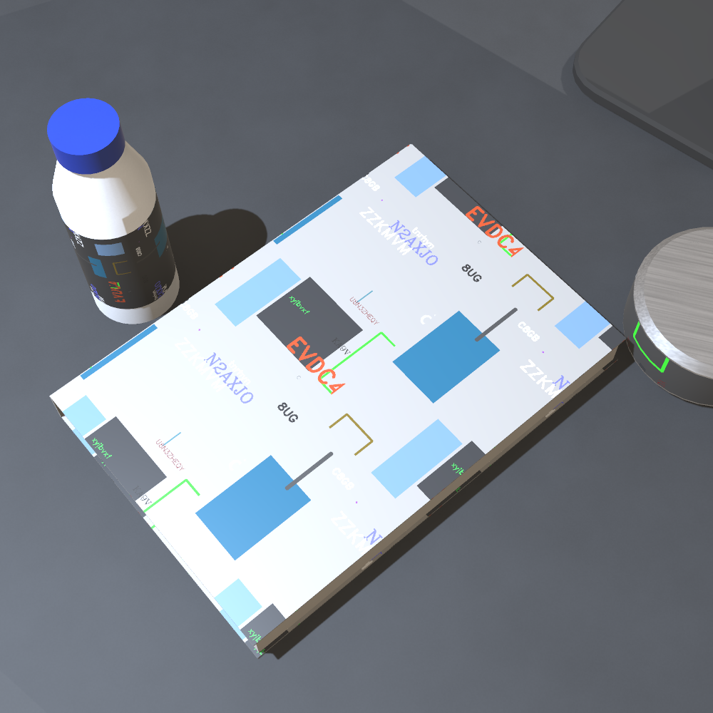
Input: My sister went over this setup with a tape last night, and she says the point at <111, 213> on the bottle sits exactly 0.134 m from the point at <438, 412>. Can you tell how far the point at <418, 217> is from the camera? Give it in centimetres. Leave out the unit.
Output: 46.5
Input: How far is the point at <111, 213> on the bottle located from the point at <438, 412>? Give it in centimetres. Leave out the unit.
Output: 13.4
